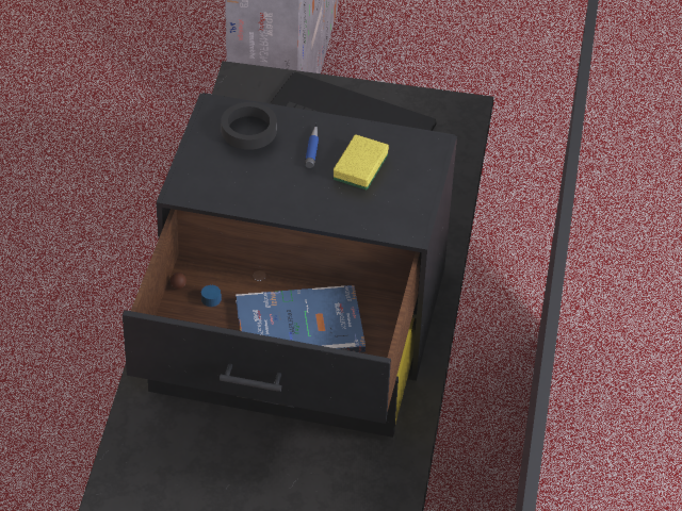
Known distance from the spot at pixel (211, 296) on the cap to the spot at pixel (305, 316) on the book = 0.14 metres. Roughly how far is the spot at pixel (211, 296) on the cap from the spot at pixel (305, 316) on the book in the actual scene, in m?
0.14
